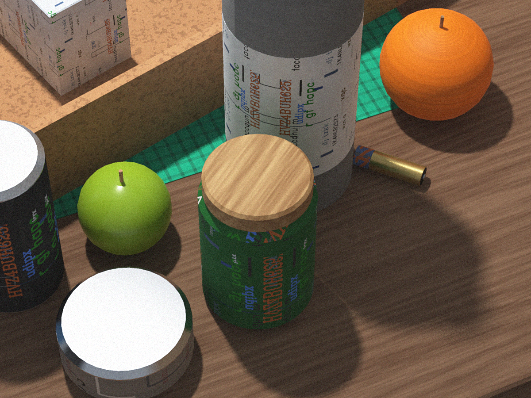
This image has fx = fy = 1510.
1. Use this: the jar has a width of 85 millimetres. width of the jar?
The jar has a width of 85 millimetres.
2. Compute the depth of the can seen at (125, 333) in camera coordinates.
Along the camera's viewing axis, the can seen at (125, 333) is 1114 millimetres out.
